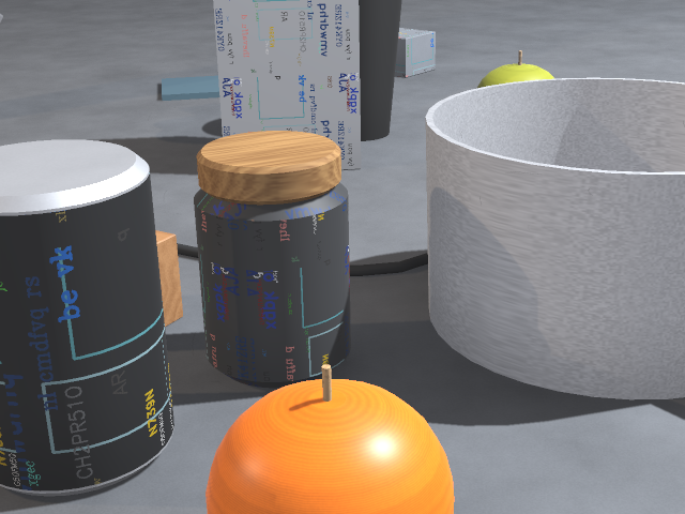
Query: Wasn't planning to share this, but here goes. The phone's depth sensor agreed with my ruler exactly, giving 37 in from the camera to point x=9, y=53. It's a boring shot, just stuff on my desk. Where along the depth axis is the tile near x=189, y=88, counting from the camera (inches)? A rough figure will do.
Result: 30 in.
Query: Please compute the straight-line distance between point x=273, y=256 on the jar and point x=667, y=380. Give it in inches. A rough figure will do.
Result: 5 in.
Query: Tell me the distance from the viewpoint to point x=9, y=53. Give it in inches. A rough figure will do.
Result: 37 in.
